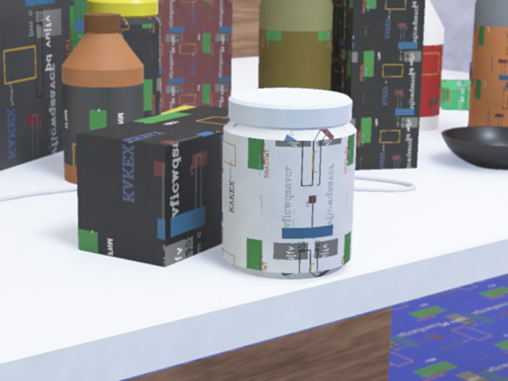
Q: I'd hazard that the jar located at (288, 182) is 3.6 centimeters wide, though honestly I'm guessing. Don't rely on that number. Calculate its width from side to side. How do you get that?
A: Distance ≈ 69.7 cm
Edges: (222, 181), (353, 185)
Span in pixels = √((353 - 222)² + (185 - 181)²) = 131 px
Focal length ≈ 1140 px
True span = distance × span in pixels / focal length = 69.7 × 131 / 1140 = 8.0 cm
